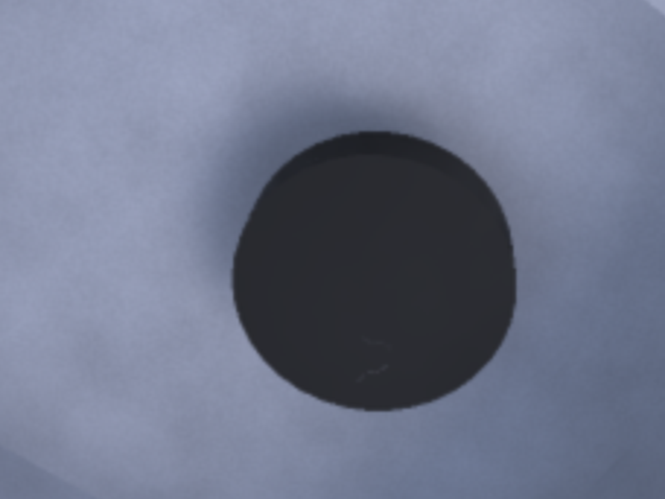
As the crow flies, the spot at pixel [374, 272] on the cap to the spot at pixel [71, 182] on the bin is 6.1 centimeters.
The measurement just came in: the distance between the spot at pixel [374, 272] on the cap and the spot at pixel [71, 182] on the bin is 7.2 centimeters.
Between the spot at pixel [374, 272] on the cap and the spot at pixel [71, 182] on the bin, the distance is 7.2 centimeters.
